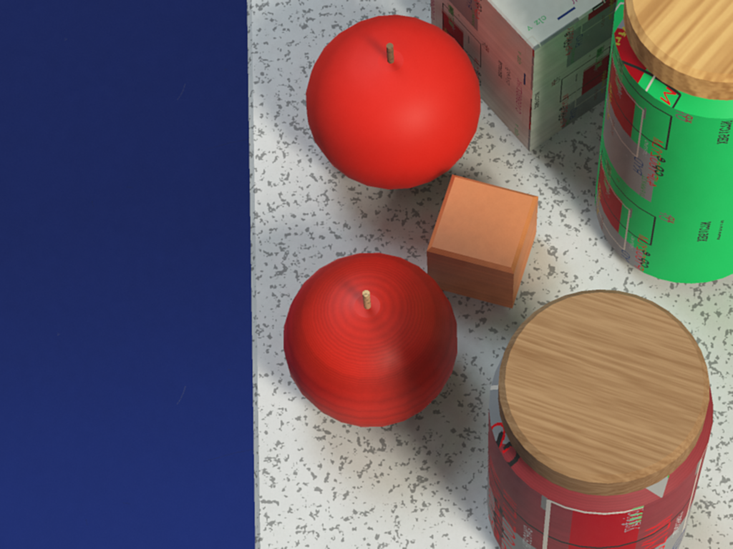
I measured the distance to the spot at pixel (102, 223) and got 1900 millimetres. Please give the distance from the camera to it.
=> The z-distance from the camera to the spot at pixel (102, 223) is 1900 millimetres.
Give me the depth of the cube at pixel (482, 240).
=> The camera is separated from the cube at pixel (482, 240) by 917 millimetres.
